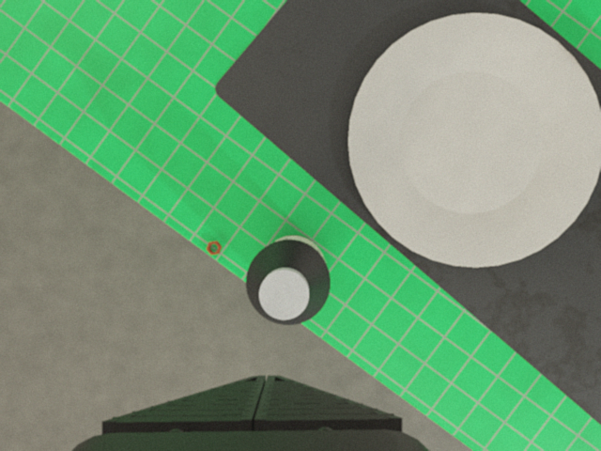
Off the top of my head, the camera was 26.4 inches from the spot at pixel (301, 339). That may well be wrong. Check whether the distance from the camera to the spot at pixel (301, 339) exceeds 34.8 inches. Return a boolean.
true
